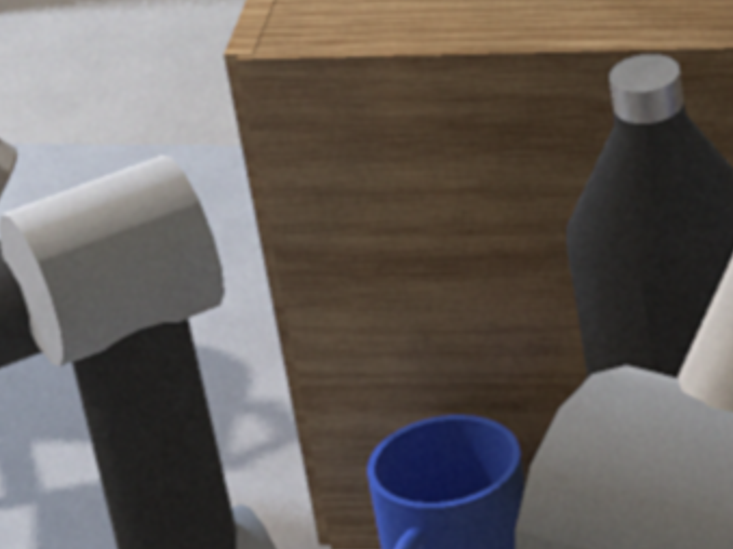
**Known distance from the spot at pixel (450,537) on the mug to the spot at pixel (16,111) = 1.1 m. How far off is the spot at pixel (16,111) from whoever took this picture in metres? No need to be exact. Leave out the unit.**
2.9

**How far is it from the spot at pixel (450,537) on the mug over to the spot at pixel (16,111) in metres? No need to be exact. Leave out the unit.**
1.1

